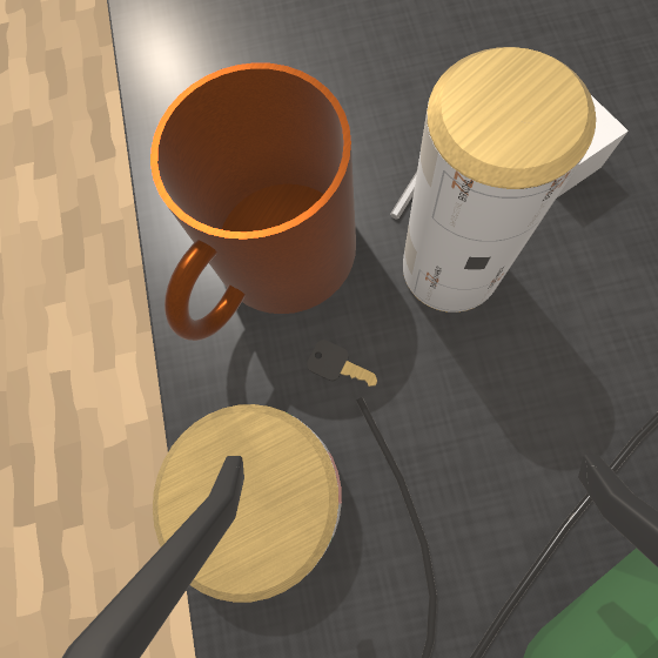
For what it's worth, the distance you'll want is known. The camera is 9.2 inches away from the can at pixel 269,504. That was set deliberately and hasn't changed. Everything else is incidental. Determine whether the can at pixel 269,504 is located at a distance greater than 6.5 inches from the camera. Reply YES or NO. YES.
